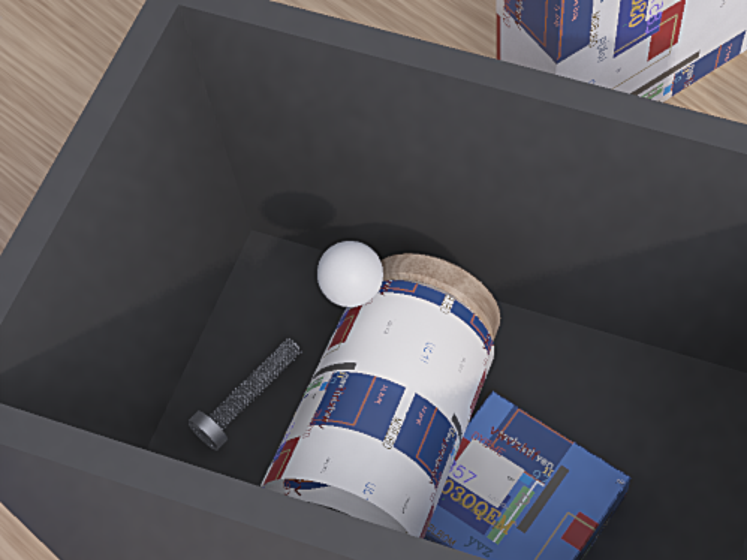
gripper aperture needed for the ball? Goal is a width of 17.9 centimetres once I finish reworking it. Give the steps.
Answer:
Distance ~ 53.9 cm
Endpoints: (318, 274), (382, 274)
Apparent size = 382 - 318 = 64 px
Focal length ~ 1290 px
Physical size = distance * apparent size / focal length = 53.9 * 64 / 1290 = 2.7 cm
